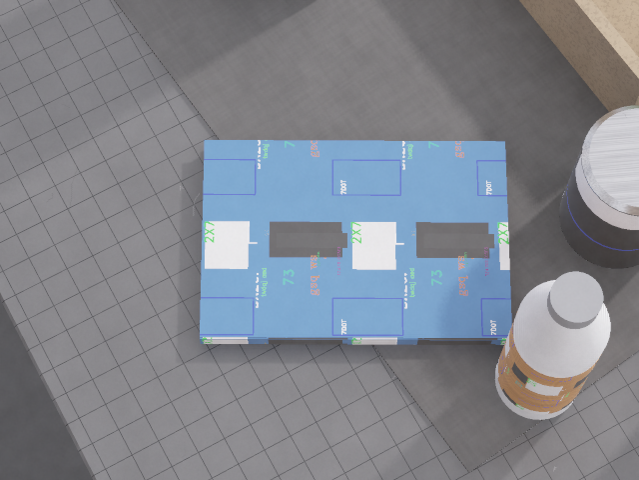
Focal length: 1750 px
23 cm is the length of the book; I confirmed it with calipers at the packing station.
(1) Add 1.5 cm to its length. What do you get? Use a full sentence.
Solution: That comes to 24.5 cm.
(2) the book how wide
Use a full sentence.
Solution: The physical width of the book comes out to 16 cm.
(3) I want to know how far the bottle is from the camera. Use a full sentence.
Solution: Along the camera's viewing axis, the bottle is 114.1 cm out.
